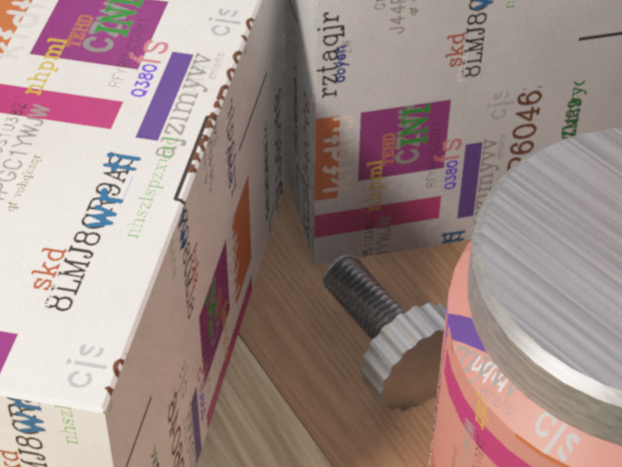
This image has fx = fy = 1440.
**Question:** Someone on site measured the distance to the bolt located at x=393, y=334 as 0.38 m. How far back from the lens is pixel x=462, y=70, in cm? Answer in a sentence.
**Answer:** The range from the camera to pixel x=462, y=70 is 39.2 centimetres.

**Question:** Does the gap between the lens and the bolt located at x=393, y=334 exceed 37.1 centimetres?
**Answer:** yes

